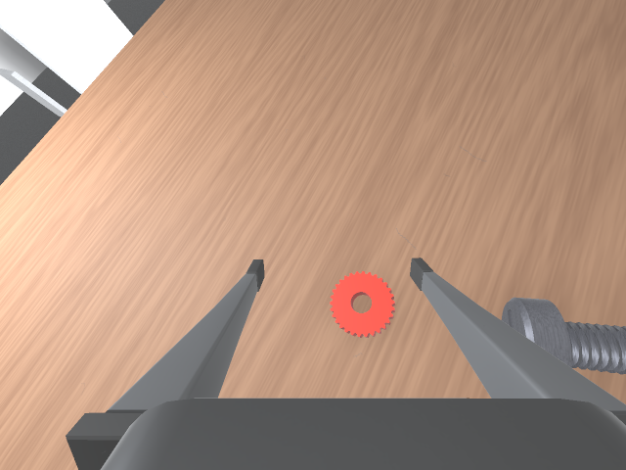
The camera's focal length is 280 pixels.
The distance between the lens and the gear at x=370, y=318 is 0.16 m.
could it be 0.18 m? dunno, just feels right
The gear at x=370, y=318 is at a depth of 0.16 m.
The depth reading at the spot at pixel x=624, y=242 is 0.15 m.
